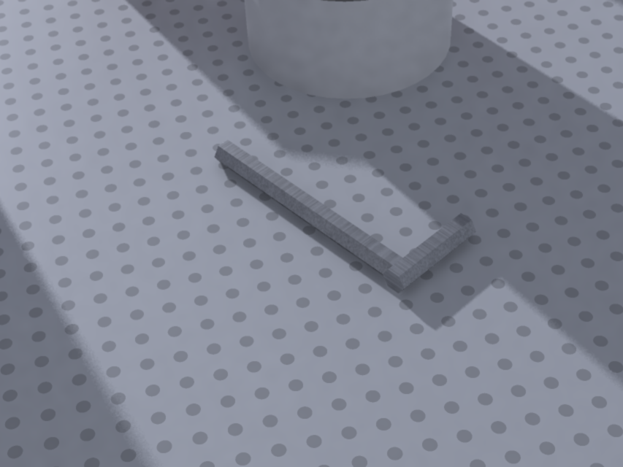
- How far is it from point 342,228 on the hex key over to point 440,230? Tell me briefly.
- Roughly 2.9 centimeters.
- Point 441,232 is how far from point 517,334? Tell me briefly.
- ~3.9 centimeters
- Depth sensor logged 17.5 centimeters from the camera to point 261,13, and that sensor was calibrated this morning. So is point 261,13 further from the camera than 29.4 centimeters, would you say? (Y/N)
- N.
